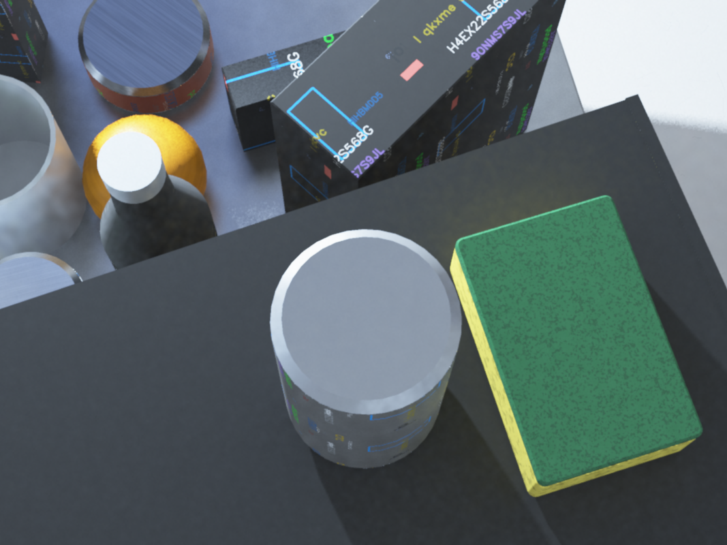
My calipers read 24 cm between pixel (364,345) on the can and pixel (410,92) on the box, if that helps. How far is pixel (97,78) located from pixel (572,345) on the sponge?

roughly 44 cm

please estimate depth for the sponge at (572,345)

roughly 56 cm

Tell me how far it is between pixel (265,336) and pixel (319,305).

roughly 13 cm

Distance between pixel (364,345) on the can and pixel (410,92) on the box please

24 cm

